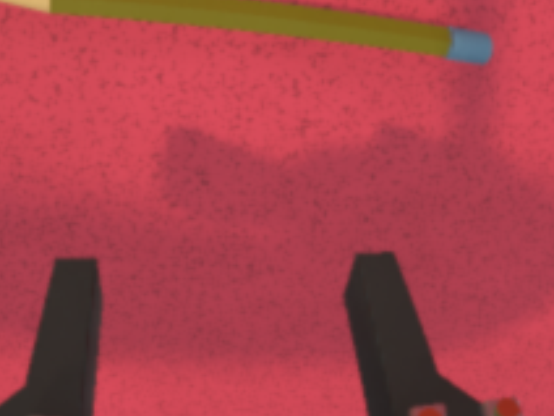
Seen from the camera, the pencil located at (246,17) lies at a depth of 15.1 centimetres.
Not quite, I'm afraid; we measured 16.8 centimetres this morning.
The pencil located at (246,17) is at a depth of 16.8 centimetres.
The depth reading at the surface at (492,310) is 30.2 centimetres.
